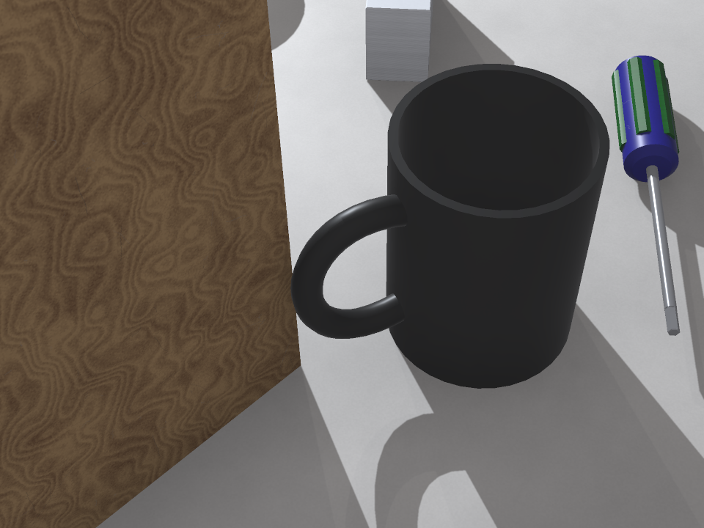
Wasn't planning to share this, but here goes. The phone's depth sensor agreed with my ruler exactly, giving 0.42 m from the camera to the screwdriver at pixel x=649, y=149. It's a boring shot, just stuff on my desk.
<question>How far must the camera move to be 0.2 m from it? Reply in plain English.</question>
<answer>That would be 0.22 m.</answer>
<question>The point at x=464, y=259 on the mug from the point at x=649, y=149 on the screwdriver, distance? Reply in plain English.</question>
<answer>Straight line: 0.129 m.</answer>
